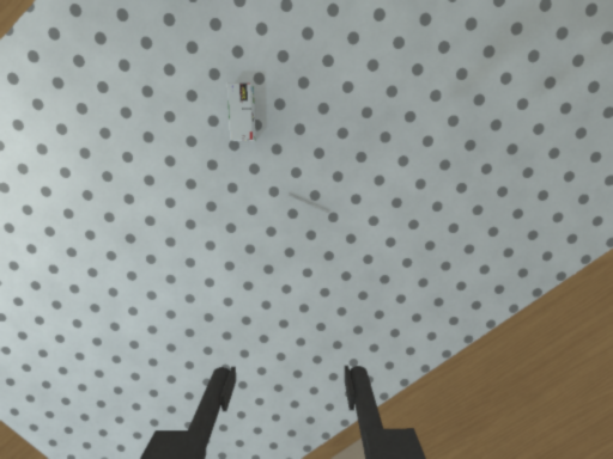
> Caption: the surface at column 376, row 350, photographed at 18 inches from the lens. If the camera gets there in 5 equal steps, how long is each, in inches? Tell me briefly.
That would be 3.6 inches.
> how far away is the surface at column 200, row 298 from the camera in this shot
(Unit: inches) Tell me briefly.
It's 17.3 inches away.
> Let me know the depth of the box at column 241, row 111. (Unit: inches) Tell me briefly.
Depth: 14.2 inches.
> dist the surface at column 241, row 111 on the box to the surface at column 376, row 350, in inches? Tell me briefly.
Straight line: 14.5 inches.
